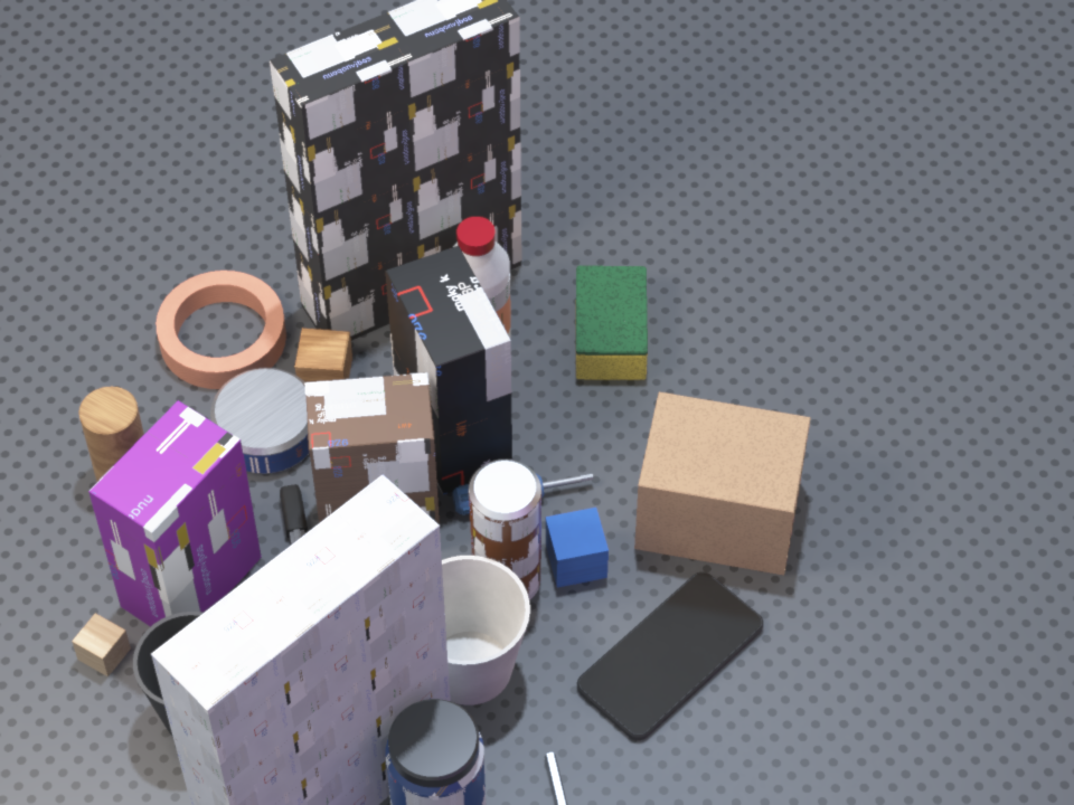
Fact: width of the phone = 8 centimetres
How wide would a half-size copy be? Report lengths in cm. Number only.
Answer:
4
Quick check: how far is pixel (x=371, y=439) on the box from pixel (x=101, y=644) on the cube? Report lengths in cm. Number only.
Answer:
30
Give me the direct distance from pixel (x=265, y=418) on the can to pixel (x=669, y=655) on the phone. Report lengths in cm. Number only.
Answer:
43
